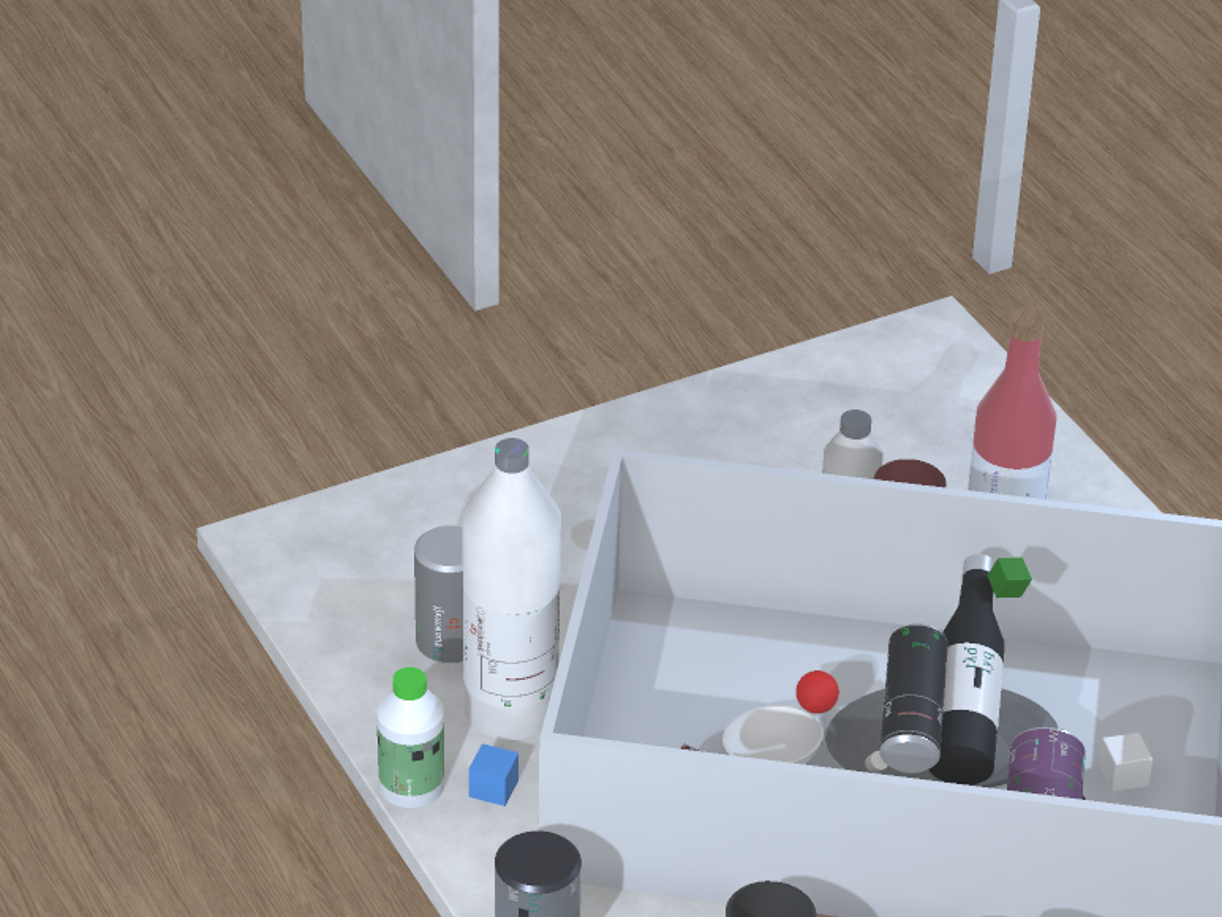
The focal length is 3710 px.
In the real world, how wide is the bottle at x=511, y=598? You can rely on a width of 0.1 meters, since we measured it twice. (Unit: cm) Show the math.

Physical size ≈ 10.0 cm (given)
So the width is 10.0 cm.
